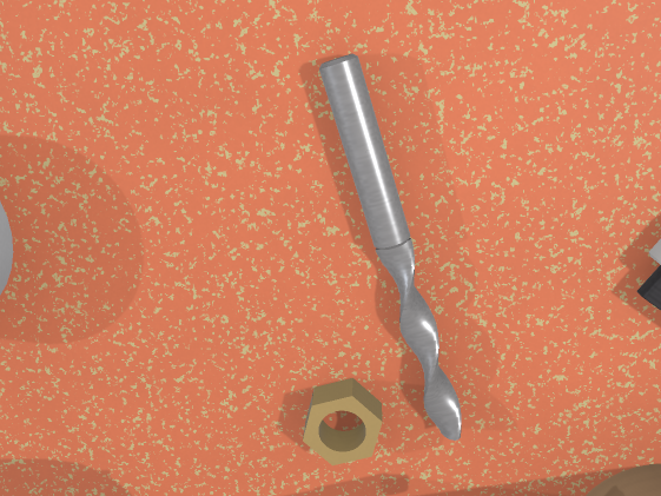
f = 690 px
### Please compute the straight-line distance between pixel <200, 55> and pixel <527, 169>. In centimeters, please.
8.3 centimeters

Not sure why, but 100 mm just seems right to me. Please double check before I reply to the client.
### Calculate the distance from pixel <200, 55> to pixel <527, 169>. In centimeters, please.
8.3 centimeters

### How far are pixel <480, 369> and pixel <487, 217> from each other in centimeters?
4.3 centimeters

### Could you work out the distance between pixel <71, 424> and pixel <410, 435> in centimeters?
9.7 centimeters

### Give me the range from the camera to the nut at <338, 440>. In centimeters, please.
19 centimeters

